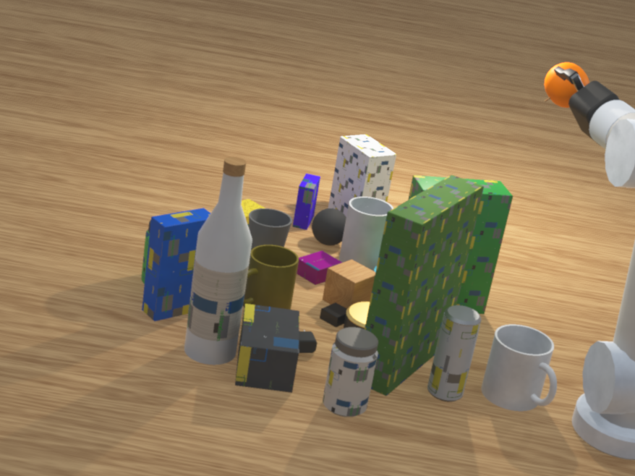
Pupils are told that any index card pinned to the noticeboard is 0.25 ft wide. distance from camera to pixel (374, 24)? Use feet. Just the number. 11.7
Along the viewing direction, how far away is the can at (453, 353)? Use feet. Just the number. 5.4
